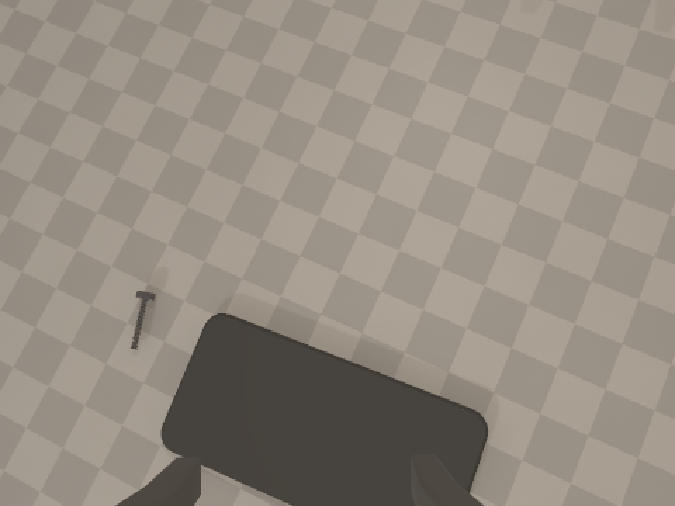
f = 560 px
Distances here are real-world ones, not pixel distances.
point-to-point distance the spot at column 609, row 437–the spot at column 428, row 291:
10.9 centimeters
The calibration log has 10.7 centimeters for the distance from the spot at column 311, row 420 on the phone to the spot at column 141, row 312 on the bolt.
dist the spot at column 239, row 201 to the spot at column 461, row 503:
22.1 centimeters
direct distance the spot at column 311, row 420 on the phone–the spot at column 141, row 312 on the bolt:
10.7 centimeters
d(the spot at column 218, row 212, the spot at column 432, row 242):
11.9 centimeters
